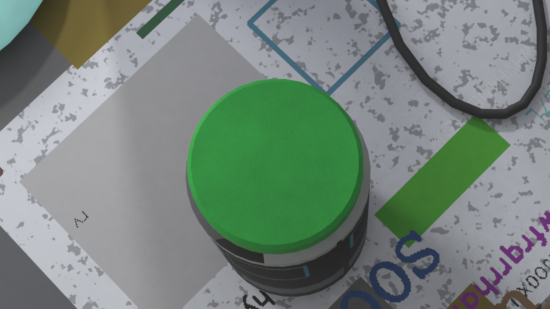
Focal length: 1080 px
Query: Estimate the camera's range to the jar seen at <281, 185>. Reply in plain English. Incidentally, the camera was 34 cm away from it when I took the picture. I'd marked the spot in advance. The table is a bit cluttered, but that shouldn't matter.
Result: The jar seen at <281, 185> sits 34 cm from the camera.
